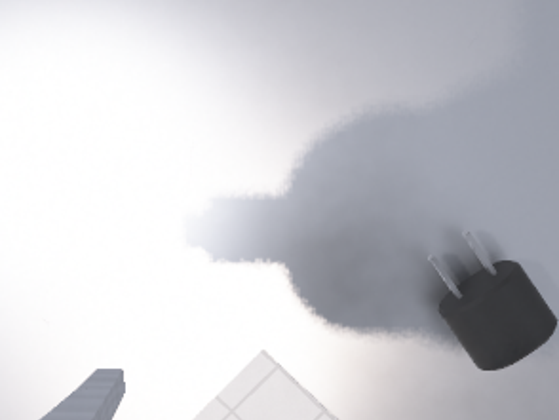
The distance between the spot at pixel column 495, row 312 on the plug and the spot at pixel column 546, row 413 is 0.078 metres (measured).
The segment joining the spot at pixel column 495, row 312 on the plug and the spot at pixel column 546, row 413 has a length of 0.078 metres.
